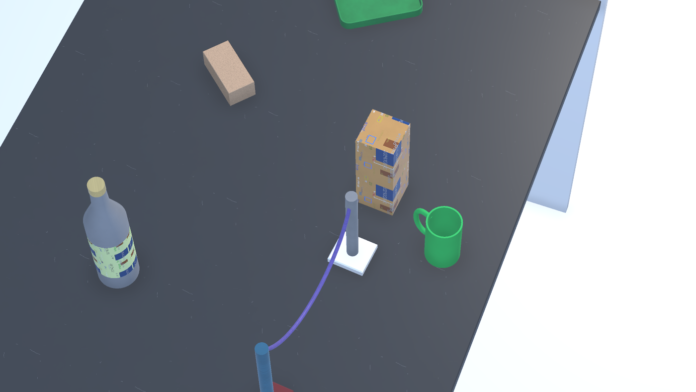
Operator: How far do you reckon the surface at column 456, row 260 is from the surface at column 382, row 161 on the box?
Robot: 0.24 meters
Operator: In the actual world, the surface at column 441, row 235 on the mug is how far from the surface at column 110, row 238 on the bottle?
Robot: 0.61 meters
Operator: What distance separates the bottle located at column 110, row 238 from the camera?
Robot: 2.96 meters
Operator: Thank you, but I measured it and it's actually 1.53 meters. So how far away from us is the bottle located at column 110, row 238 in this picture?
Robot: 1.53 meters
